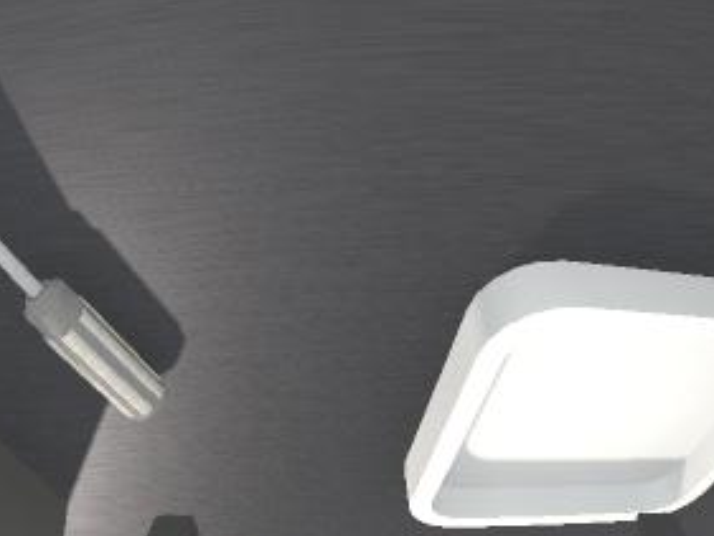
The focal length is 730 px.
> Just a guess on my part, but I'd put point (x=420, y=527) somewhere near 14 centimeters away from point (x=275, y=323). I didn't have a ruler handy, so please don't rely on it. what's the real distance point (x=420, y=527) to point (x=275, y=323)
12.6 centimeters.
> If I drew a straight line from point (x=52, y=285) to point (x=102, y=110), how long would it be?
4.4 centimeters.
